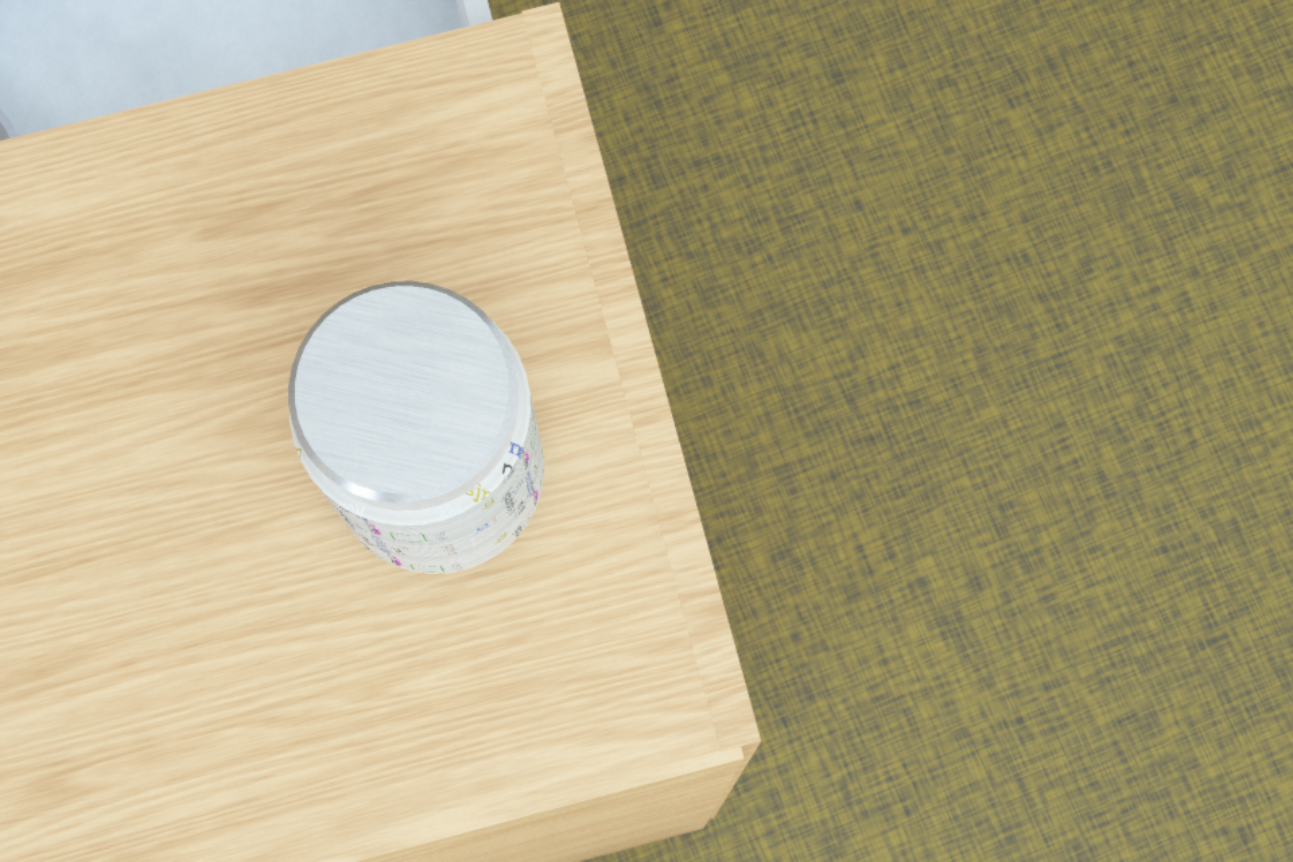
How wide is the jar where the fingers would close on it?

64mm.

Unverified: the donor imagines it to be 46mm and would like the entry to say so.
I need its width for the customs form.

64mm.

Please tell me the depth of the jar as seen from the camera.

555mm.

